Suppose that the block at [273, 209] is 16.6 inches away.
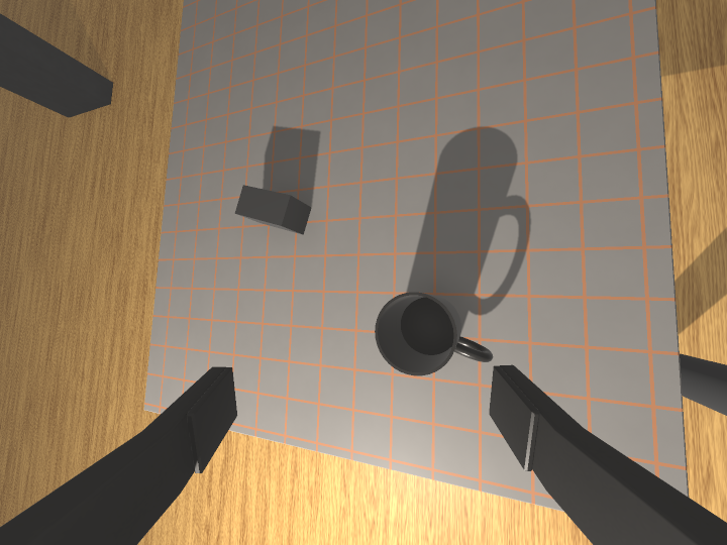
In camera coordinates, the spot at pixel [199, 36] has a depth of 23.8 inches.
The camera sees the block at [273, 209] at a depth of 16.6 inches.
